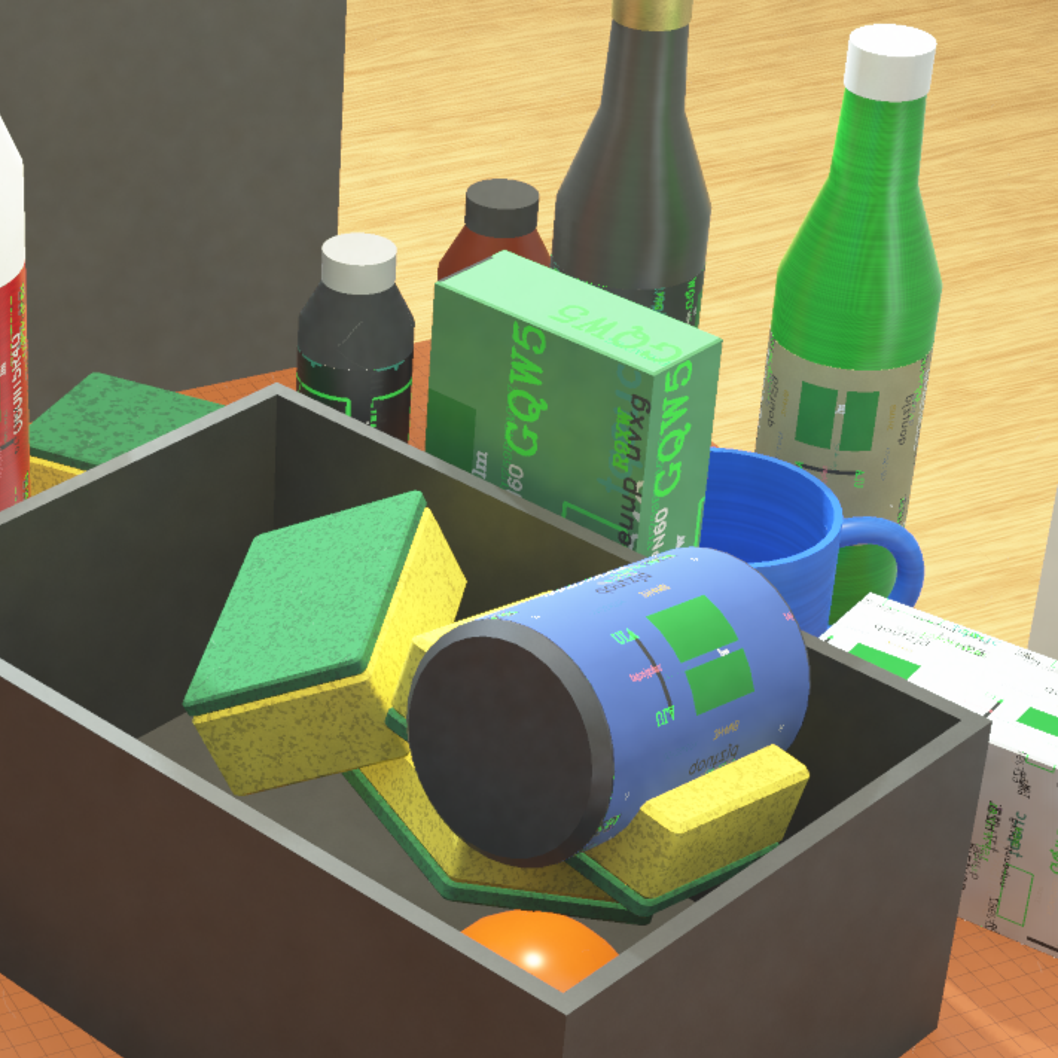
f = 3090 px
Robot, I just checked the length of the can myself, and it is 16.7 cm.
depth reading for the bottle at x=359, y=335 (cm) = 164.7
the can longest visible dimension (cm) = 16.7
